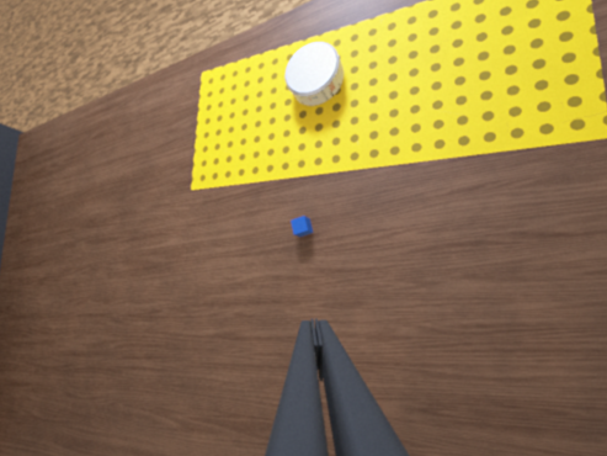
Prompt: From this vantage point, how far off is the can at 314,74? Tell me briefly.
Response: Depth: 46 cm.

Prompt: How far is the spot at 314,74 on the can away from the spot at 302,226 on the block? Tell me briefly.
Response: They're about 22.1 cm apart.

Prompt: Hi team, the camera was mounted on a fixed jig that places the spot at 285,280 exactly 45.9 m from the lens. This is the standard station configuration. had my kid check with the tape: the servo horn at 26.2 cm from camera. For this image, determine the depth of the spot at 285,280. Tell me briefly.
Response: 45.9 m can't be right. It looks like about 45.9 cm.

